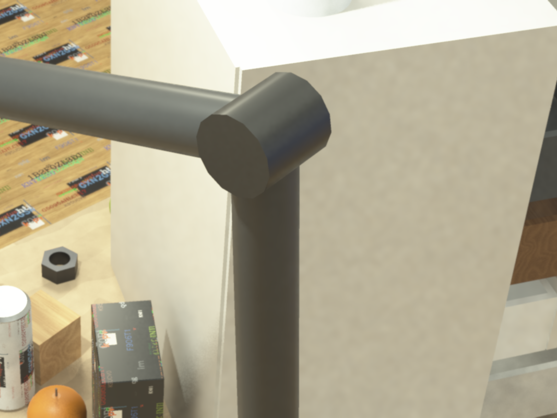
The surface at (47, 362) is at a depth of 62.4 inches.
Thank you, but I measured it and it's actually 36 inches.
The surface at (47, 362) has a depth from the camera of 36 inches.
